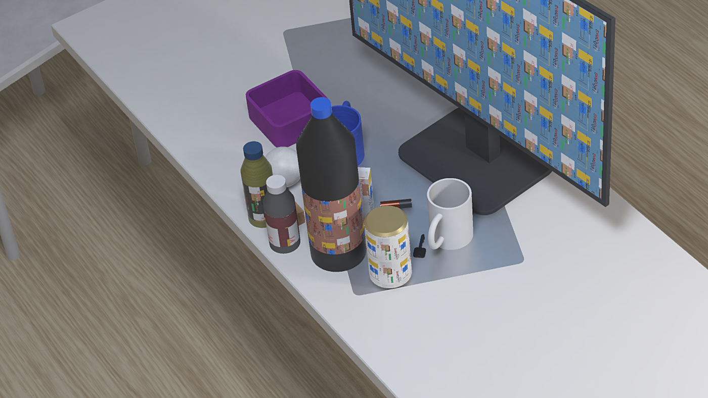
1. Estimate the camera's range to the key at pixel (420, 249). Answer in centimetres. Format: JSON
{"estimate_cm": 278}
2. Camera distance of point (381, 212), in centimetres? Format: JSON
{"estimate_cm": 268}
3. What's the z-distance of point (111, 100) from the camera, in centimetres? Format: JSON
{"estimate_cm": 417}
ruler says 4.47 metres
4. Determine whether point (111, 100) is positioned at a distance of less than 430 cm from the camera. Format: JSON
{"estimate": false}
